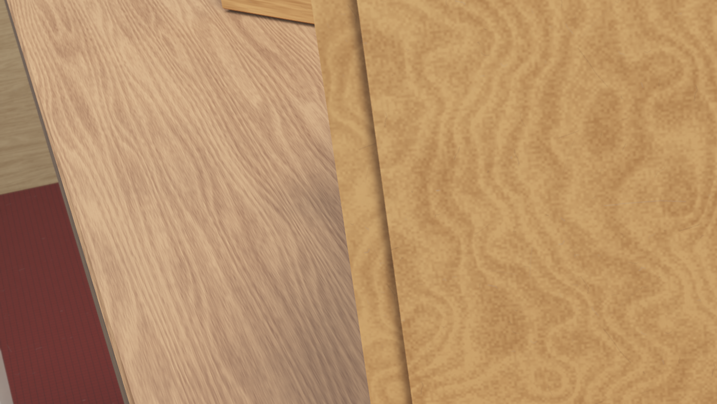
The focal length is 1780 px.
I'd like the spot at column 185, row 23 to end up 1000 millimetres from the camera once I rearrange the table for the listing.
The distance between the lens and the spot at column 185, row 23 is 1211 millimetres.
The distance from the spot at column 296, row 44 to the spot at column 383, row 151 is 595 millimetres.
